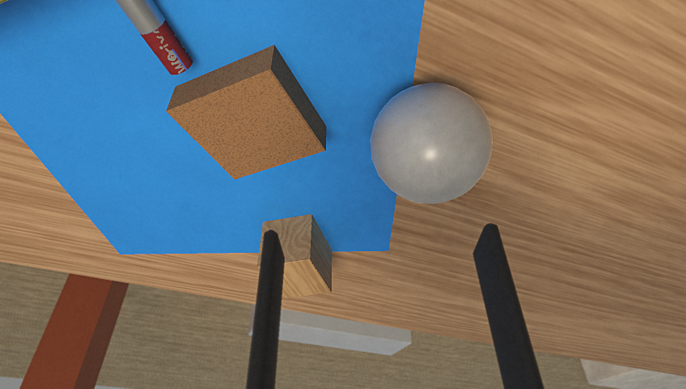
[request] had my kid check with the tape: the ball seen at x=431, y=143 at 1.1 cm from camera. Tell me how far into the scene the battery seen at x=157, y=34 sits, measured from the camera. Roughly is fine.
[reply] about 20 cm
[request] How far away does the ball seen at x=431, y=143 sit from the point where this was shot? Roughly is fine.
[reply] About 20 cm, going by the photo. Is 1.1 cm a typo?
